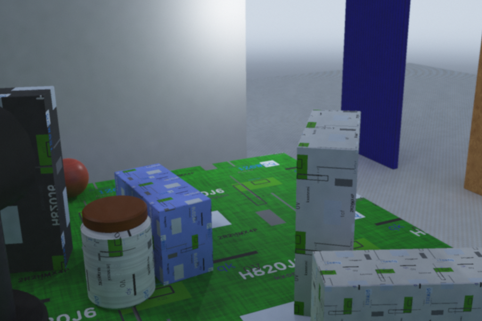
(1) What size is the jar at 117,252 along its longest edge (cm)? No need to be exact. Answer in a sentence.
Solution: It measures roughly 13 cm.
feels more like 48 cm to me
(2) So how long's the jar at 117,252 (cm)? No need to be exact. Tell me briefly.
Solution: Maybe 13 cm.
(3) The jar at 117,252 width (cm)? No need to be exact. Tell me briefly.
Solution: 7 cm
